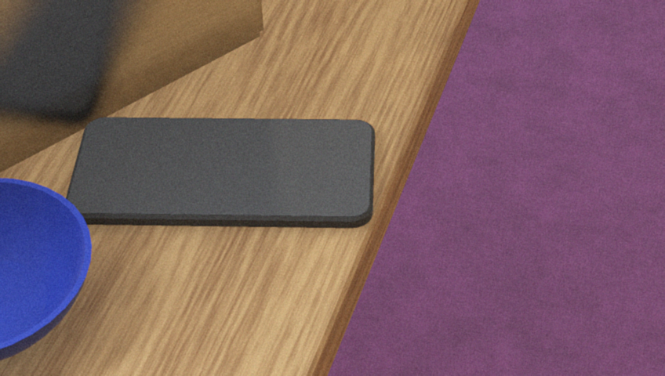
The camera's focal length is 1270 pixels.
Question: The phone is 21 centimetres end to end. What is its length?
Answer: 21 centimetres

